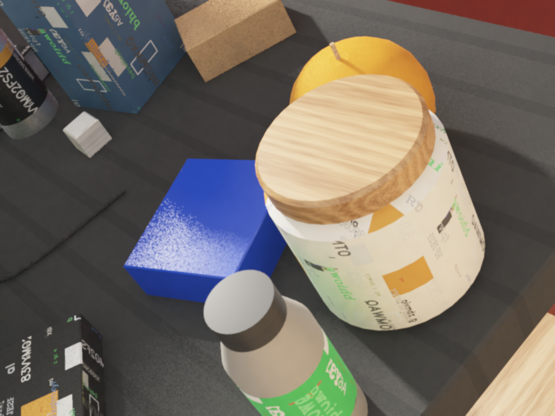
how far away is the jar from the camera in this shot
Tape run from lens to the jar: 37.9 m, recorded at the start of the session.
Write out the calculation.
37.9 m can't be right, so I'll go by the picture.
Real size ≈ 8.3 cm
Endpoints: (283, 236), (460, 170)
Size in pixels = √((460 - 283)² + (236 - 170)²) = 189 px
Focal length ≈ 860 px
Depth = focal length × real size / size in pixels = 860 × 8.3 / 189 = 37.8 cm
